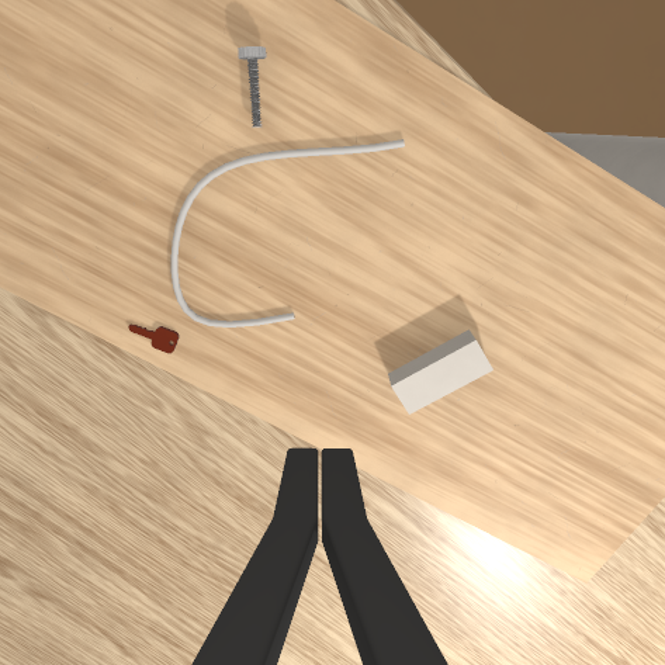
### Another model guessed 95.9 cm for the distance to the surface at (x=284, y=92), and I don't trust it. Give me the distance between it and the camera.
40.5 cm

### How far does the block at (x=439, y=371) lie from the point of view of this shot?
45.6 cm

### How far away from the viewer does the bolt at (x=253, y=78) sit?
38.9 cm

